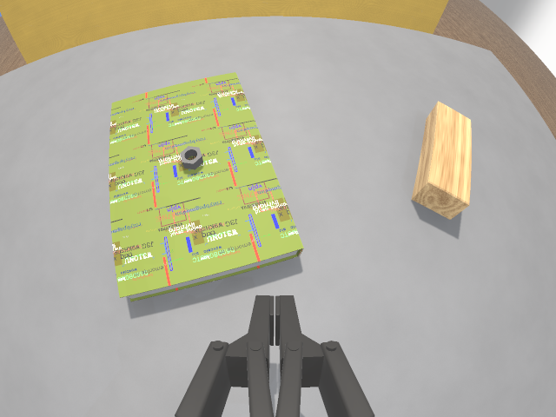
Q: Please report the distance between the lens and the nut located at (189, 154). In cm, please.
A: It's roughly 21.7cm from the lens.
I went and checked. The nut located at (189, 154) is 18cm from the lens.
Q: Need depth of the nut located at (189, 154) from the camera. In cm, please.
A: It's 18cm away.
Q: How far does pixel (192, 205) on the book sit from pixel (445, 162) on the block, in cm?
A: It comes to 18.1cm.
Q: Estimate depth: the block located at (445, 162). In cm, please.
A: It's 18.6cm away.
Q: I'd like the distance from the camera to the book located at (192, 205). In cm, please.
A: 16.7cm from the camera.
